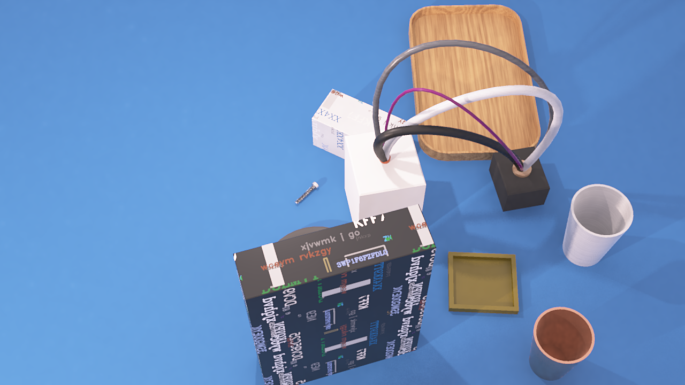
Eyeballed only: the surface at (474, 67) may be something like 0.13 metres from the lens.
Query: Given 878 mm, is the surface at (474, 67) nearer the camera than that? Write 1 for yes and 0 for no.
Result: 0
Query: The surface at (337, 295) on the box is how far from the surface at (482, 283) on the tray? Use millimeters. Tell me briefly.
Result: Approximately 346 mm.
